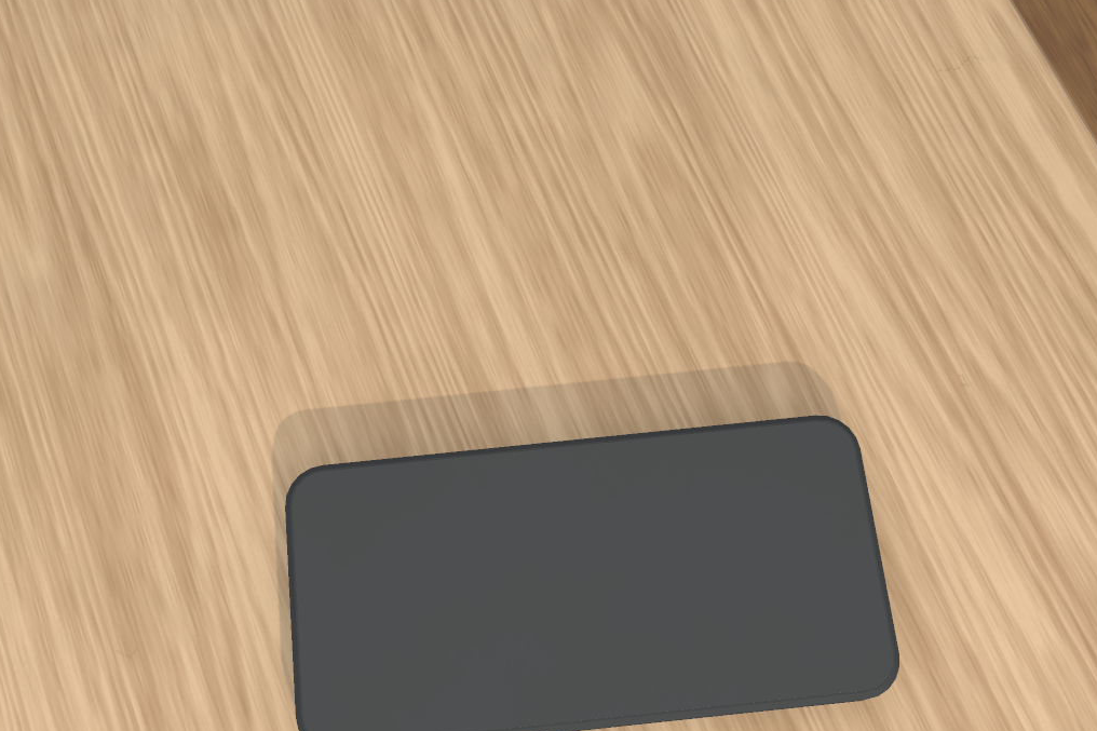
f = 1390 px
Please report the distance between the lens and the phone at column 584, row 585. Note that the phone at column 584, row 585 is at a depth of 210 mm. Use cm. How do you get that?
Depth ~ 21.0 cm (from the question)
No estimate is needed, so the answer is 21.0 cm.
